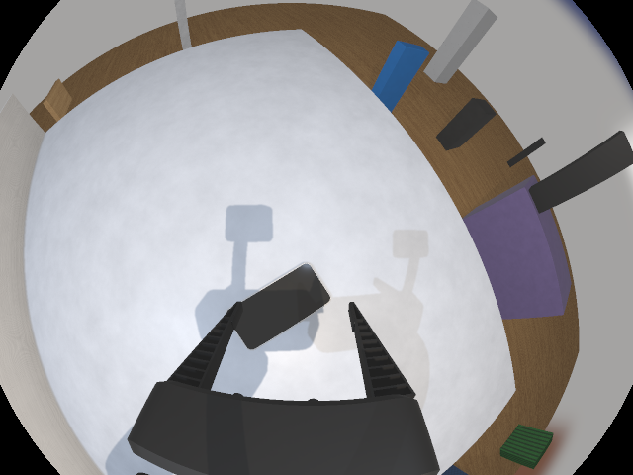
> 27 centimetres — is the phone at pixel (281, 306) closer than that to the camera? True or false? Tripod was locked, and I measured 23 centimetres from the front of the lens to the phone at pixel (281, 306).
True.
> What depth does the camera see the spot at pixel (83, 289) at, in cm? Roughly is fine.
18
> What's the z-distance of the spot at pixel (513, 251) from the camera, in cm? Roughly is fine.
80
